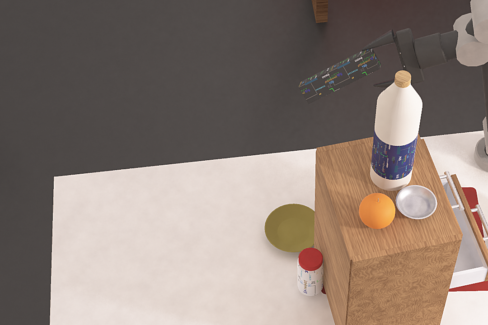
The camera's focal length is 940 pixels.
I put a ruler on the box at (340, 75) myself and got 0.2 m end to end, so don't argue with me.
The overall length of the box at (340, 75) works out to 0.2 m.
